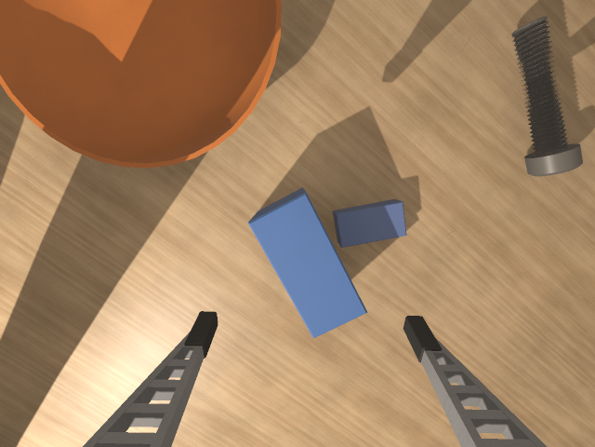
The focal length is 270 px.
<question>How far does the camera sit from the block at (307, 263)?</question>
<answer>Roughly 174 mm</answer>
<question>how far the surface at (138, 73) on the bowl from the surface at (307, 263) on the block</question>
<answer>Roughly 186 mm</answer>
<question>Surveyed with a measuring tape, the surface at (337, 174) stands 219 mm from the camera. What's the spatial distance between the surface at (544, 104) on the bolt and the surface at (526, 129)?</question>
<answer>Roughly 28 mm</answer>
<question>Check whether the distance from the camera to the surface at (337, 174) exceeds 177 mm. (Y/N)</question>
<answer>Y</answer>
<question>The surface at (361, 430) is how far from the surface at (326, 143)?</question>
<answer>Roughly 276 mm</answer>
